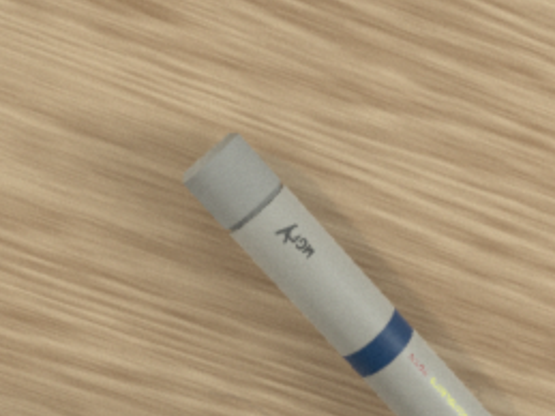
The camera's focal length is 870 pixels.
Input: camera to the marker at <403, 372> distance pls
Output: In camera coordinates, the marker at <403, 372> has a depth of 14.1 cm.
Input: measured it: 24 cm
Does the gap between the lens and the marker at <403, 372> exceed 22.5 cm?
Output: yes
